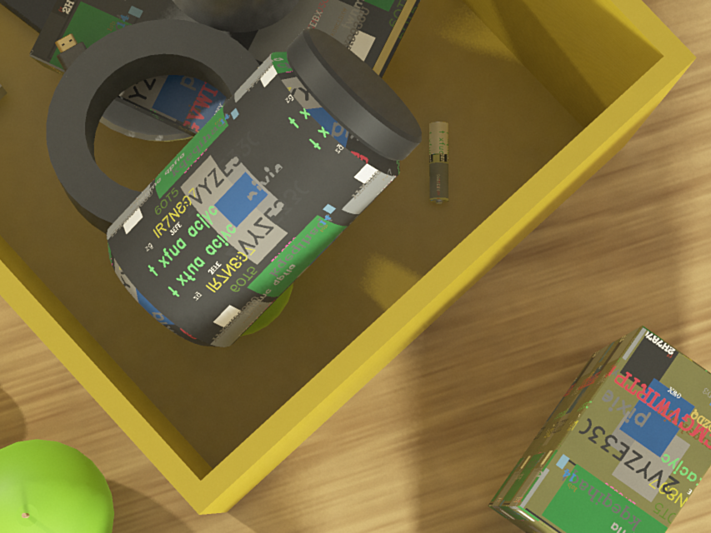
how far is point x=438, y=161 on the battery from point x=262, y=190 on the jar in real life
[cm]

Around 23.7 centimeters.

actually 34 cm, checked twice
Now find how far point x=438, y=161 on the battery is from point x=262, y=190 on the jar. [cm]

I get 34 centimeters.

